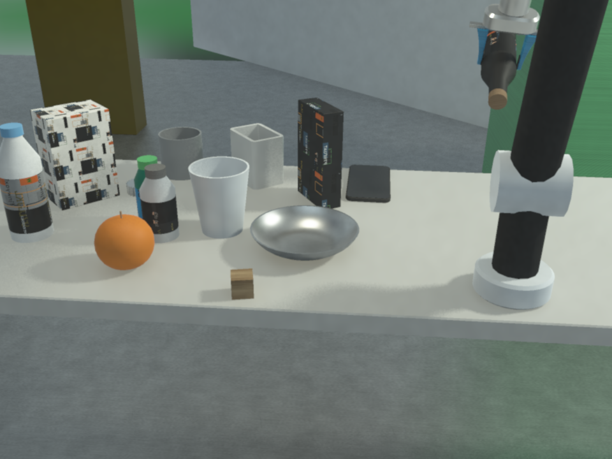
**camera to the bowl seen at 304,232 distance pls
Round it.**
99 centimeters

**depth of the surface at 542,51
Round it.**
65 centimeters

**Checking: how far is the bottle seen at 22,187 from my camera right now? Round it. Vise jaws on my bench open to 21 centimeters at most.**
92 centimeters

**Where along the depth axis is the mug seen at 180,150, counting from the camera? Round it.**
116 centimeters

